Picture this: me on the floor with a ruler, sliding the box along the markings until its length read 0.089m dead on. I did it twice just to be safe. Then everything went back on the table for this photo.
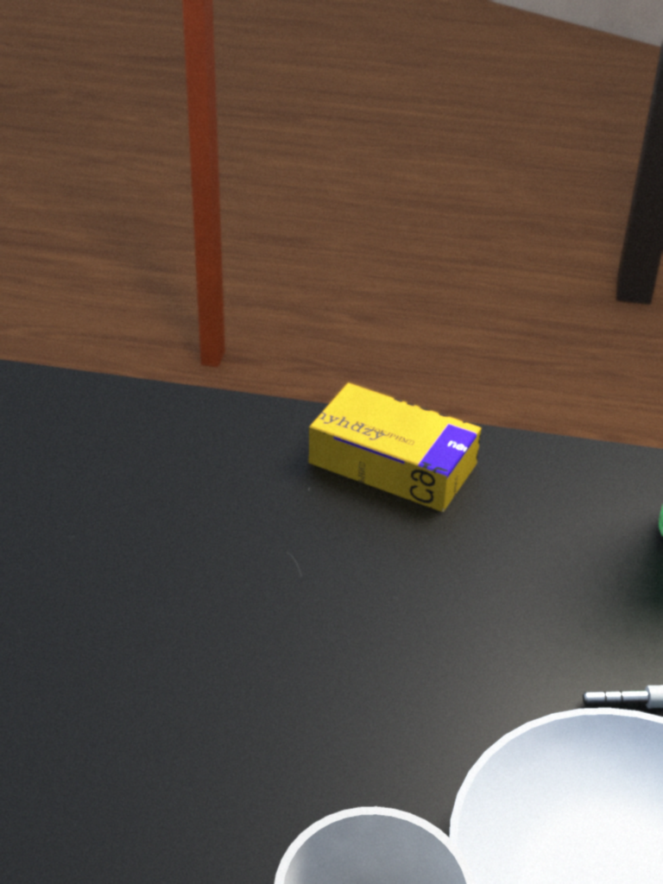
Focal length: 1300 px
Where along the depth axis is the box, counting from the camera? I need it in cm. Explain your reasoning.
Physical size ≈ 8.9 cm (from the question)
Opposite edges: (316, 419), (469, 472)
Size in the image = √((469 - 316)² + (472 - 419)²) = 162 px
Distance = focal length · physical size / size in the image = 1300 · 8.9 / 162 = 71.4 cm
